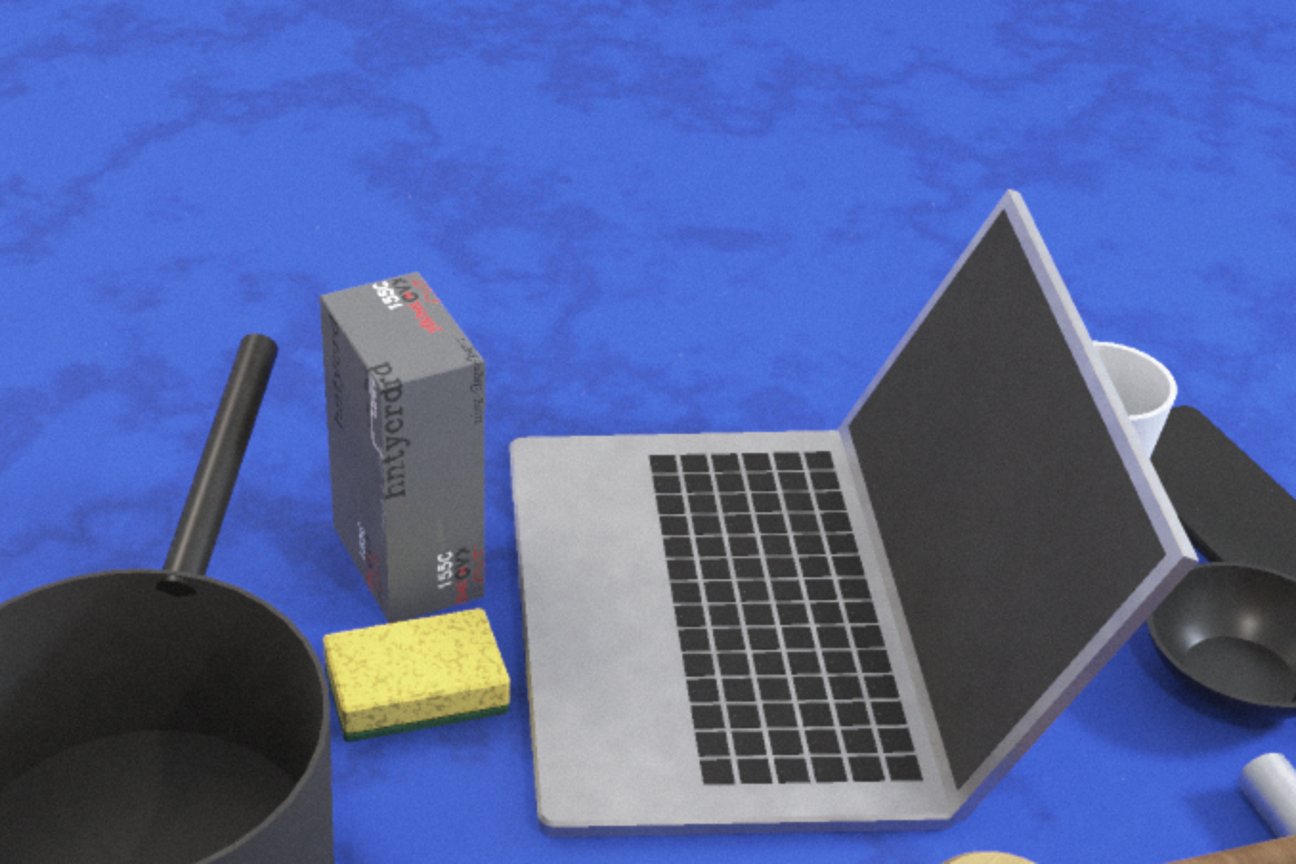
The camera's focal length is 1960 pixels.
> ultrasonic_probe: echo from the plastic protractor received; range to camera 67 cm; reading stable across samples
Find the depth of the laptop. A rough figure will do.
111 cm, roughly.
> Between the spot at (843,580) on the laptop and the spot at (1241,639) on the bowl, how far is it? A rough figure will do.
About 22 cm, straight-line.
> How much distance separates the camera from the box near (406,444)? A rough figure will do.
It's roughly 104 cm from the lens.
